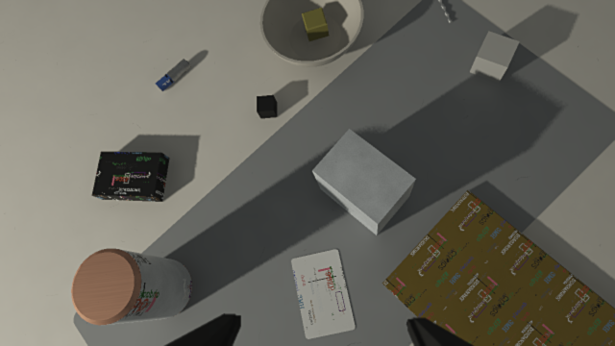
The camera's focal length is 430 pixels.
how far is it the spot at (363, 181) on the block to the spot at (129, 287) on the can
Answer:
23.3 centimeters
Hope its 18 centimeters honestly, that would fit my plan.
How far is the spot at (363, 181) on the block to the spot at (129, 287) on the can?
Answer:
23.3 centimeters
